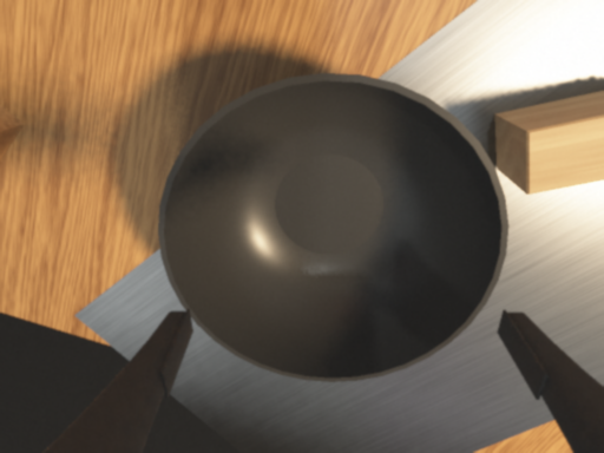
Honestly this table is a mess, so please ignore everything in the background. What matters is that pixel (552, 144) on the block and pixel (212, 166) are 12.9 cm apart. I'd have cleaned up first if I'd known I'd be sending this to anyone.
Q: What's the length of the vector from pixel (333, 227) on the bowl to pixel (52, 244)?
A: I get 15.1 cm.
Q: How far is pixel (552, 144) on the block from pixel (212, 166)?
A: I get 12.9 cm.
